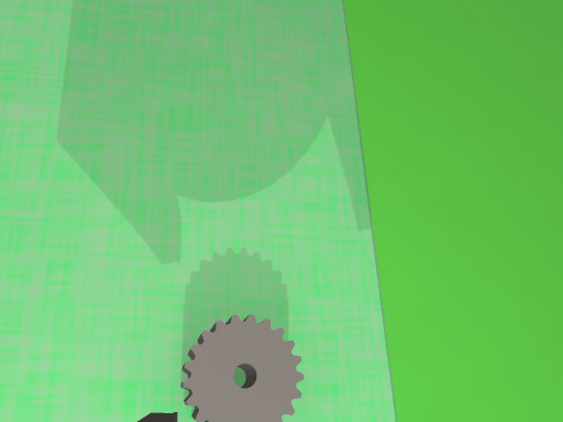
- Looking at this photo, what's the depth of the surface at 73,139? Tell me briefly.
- The camera is separated from the surface at 73,139 by 17 cm.
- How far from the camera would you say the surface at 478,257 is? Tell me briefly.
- The distance from the camera to the surface at 478,257 is 98 cm.
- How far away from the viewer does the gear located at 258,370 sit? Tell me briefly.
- The depth of the gear located at 258,370 is 14 cm.
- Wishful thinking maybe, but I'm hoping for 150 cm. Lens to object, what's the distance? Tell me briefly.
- The camera sees the gear located at 258,370 at a depth of 14 cm.
